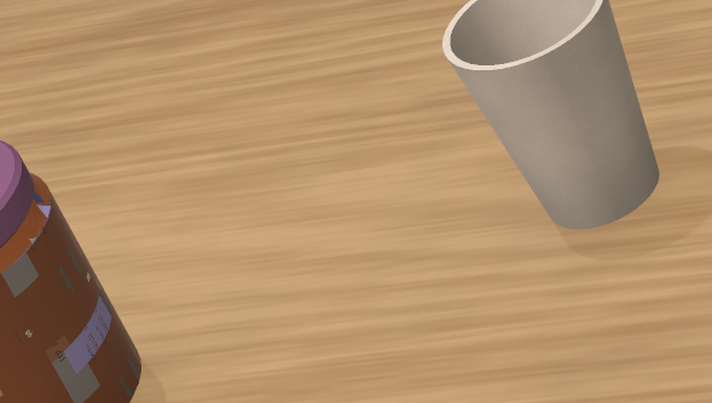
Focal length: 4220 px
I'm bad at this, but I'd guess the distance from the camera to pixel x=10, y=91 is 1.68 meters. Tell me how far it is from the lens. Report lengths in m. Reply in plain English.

The z-distance from the camera to pixel x=10, y=91 is 1.87 meters.

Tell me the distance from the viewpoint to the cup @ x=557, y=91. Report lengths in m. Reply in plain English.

Along the camera's viewing axis, the cup @ x=557, y=91 is 1.56 meters out.

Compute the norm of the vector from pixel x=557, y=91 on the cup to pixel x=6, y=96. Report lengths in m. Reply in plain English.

A string stretched from pixel x=557, y=91 on the cup to pixel x=6, y=96 would measure 0.39 meters.

